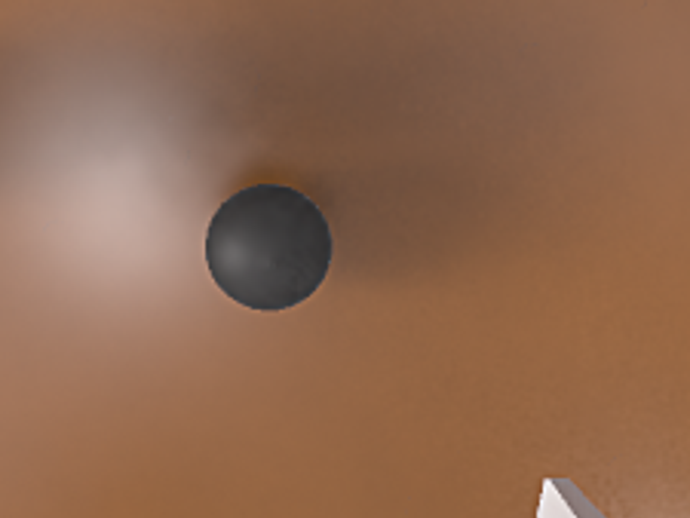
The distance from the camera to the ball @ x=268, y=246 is 21.3 cm.
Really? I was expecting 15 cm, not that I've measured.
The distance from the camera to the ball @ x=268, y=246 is 21.3 cm.
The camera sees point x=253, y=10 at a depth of 23.2 cm.
